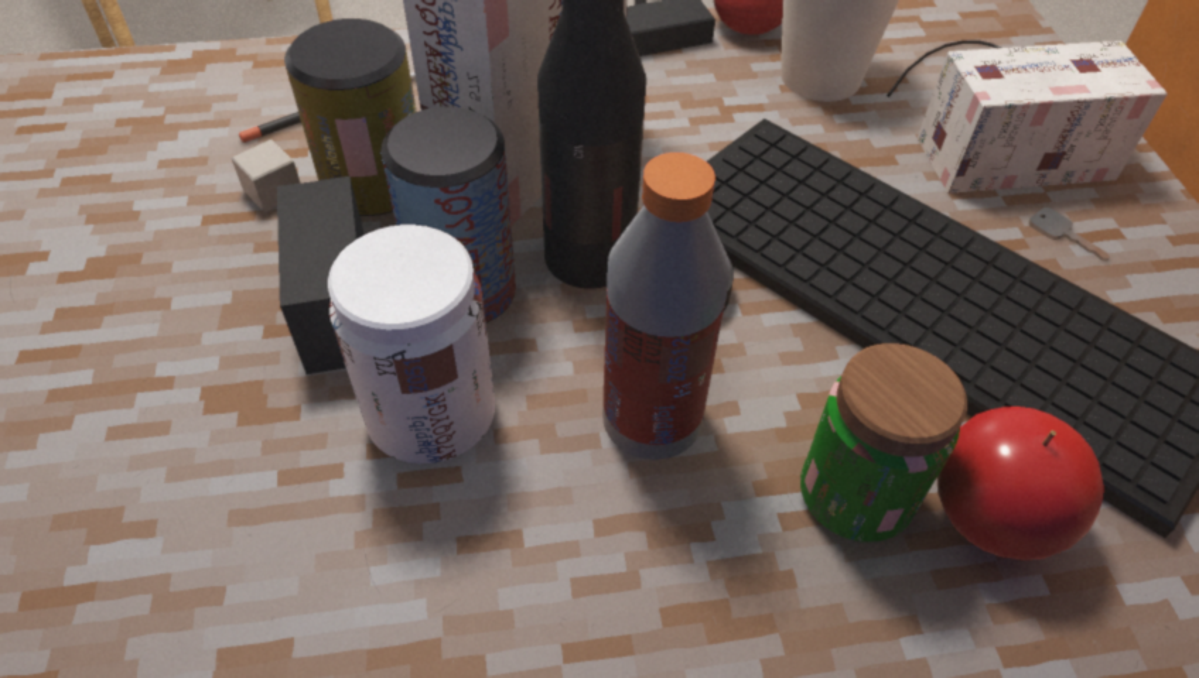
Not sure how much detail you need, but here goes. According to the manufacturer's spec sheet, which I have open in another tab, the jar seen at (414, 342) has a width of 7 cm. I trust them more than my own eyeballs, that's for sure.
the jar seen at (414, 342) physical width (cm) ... 7
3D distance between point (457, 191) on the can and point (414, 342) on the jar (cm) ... 10
